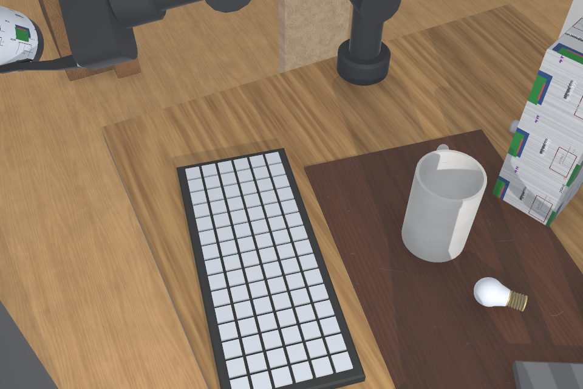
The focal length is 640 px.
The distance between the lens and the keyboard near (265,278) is 64 cm.
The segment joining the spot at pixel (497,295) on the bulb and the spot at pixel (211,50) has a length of 160 cm.
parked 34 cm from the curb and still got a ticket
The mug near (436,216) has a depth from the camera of 62 cm.
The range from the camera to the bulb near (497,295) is 62 cm.
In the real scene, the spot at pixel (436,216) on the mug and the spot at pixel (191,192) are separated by 27 cm, point to point.
